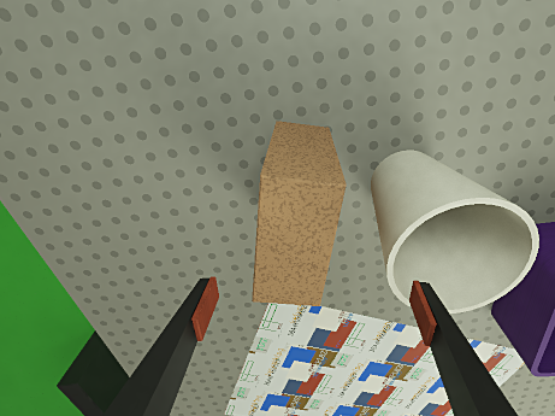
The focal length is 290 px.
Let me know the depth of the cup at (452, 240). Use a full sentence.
Along the camera's viewing axis, the cup at (452, 240) is 6.8 inches out.
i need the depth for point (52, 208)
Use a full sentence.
Seen from the camera, point (52, 208) lies at a depth of 9.3 inches.
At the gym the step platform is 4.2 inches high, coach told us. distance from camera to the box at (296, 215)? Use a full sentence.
The camera sees the box at (296, 215) at a depth of 4.8 inches.
